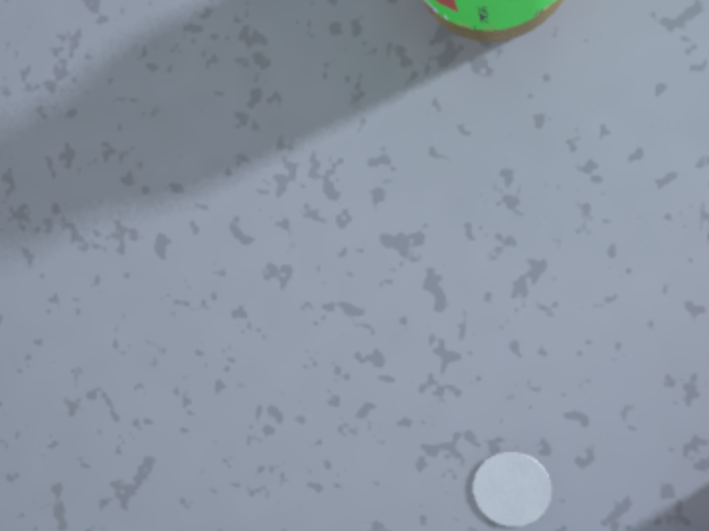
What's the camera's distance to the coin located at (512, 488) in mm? 225
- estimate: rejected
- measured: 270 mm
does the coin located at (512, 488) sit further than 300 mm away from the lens No
